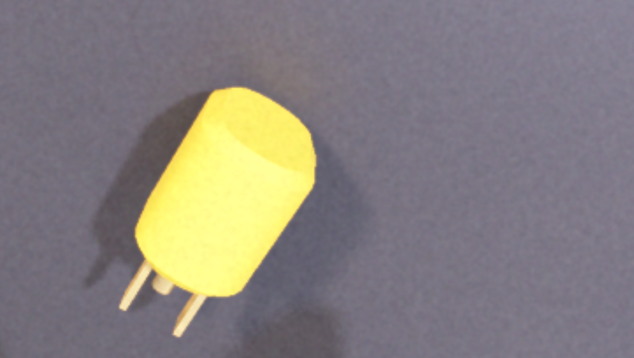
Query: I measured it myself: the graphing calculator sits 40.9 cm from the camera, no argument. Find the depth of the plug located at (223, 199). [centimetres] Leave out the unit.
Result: 15.8
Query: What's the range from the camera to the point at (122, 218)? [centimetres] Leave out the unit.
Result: 20.1
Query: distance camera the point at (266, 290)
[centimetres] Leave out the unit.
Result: 20.9
